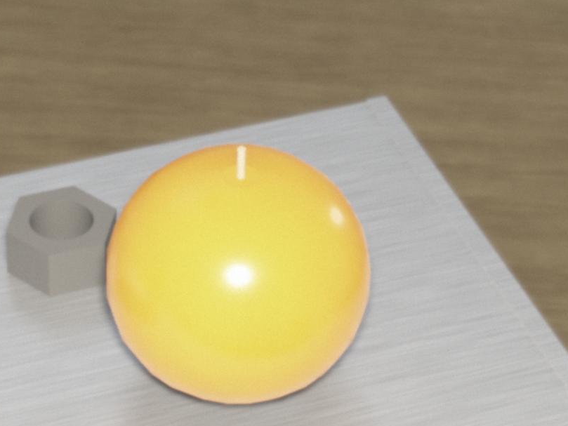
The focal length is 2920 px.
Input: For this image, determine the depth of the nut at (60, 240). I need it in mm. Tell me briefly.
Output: Its depth is about 926 millimetres.
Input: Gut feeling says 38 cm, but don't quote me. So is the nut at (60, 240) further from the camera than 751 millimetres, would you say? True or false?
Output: True.
